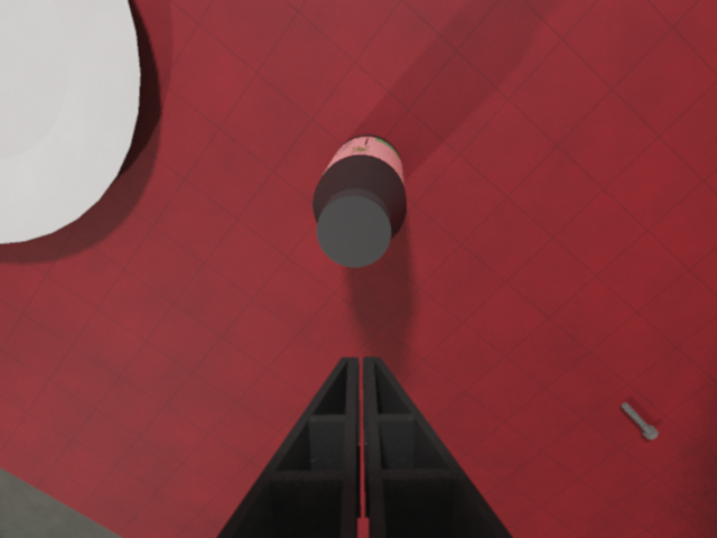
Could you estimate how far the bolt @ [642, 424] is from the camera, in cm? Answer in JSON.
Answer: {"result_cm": 37.3}
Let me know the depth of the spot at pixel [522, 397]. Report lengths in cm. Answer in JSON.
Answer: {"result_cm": 37.8}
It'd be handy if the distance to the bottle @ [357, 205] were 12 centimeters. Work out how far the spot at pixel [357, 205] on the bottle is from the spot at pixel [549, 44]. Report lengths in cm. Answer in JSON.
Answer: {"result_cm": 18}
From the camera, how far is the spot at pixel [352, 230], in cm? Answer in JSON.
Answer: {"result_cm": 19.6}
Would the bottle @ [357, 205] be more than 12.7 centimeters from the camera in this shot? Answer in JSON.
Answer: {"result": true}
